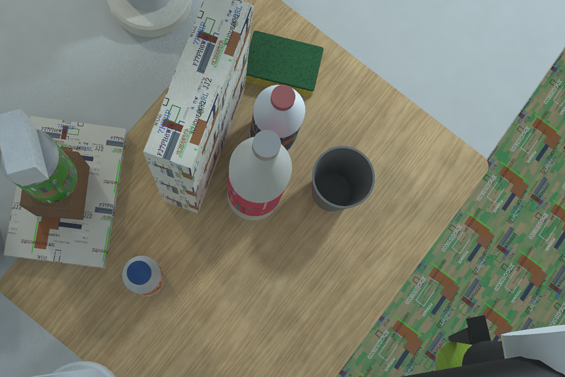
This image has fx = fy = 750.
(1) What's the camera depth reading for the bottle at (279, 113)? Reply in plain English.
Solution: That's 94.9 centimetres.
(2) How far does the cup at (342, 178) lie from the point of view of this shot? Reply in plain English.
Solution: It's roughly 110.3 centimetres from the lens.
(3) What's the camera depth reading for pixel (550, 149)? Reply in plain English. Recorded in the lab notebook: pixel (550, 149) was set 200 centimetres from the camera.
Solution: The depth is 200 centimetres.
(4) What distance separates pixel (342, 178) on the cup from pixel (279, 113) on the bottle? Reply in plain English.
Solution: Straight line: 19.6 centimetres.
